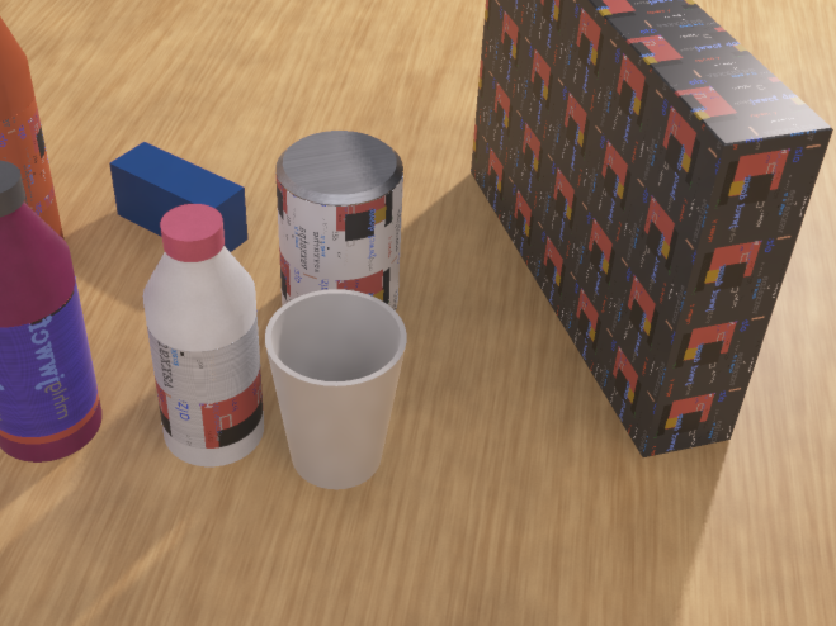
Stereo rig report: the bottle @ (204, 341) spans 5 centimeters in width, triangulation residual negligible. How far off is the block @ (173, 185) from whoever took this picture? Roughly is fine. Roughly 68 centimeters
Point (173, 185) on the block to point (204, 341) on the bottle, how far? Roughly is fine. Roughly 20 centimeters
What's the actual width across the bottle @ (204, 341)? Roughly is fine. 5 centimeters
